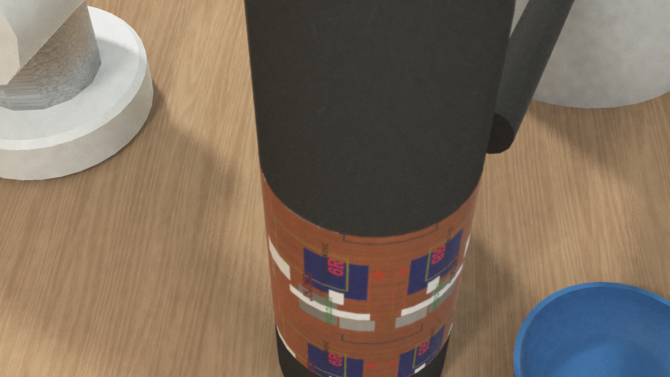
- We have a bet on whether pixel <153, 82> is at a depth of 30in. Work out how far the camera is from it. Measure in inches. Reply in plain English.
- The distance between the lens and pixel <153, 82> is 23in.
